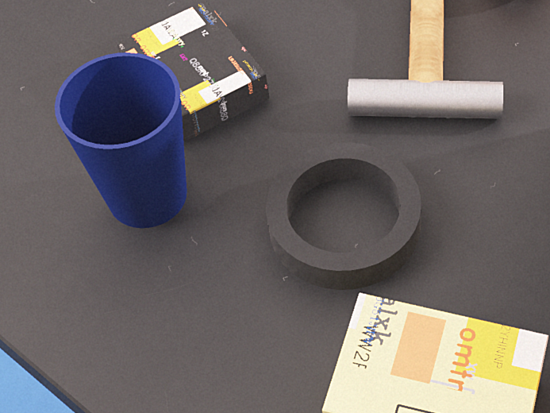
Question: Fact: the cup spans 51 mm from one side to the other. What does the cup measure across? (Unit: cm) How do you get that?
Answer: True size ≈ 5.1 cm (from the question)
So the width is 5.1 cm.
